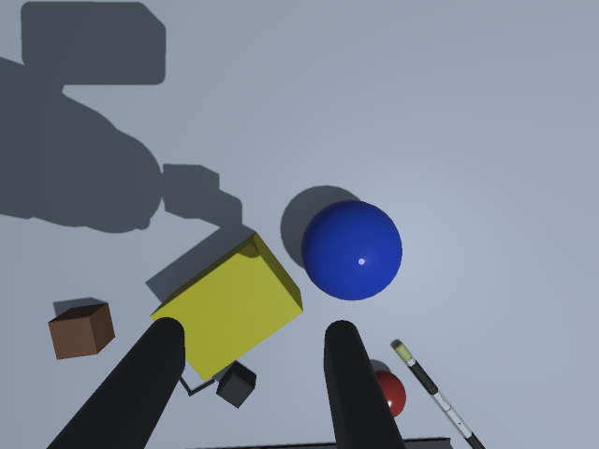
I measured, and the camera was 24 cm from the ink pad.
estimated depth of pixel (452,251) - 28 cm
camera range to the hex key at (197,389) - 28 cm
